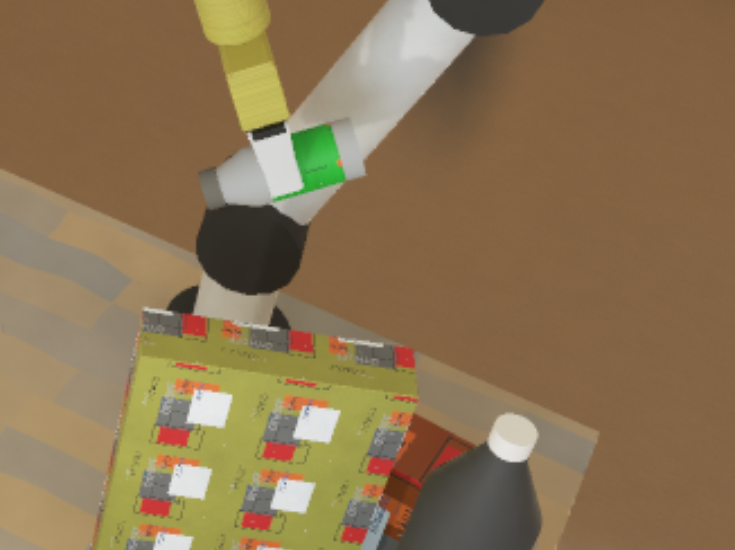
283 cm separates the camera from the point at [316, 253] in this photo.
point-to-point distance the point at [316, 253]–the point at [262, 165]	164 cm
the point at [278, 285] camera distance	148 cm
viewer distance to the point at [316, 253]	283 cm
